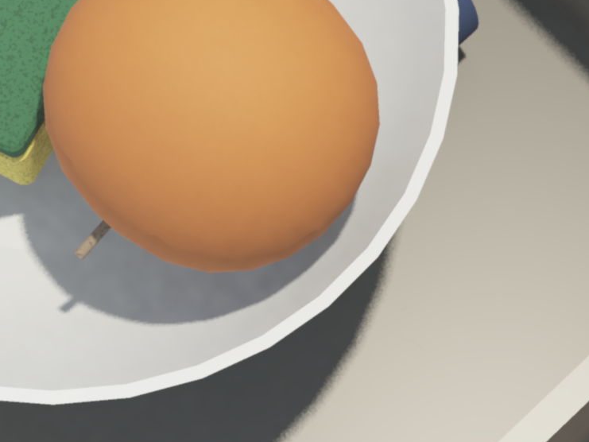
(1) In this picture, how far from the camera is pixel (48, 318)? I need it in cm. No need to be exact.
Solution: 65
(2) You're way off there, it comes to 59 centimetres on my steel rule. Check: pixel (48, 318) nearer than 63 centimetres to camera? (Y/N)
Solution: Y
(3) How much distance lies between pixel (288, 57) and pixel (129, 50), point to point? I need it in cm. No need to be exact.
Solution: 3
